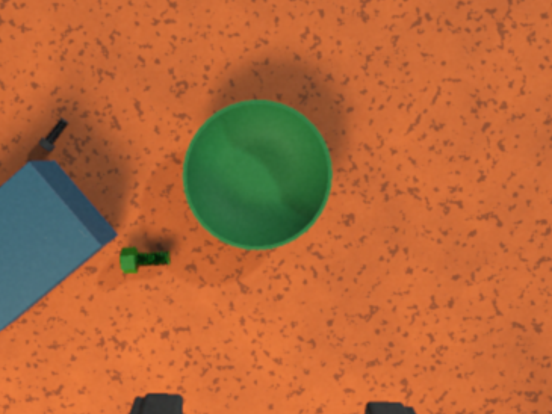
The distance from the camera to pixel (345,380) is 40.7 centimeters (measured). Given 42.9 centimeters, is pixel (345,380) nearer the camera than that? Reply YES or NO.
YES

